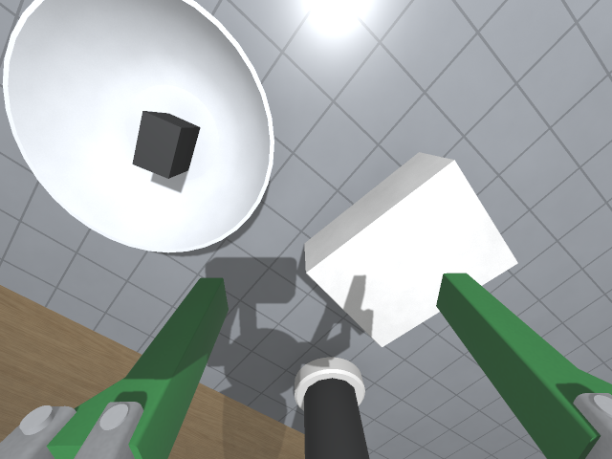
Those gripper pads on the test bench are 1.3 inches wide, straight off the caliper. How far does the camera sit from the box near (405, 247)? about 8 inches
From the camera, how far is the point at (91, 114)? about 8 inches
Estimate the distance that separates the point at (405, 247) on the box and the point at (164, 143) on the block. about 7.7 inches
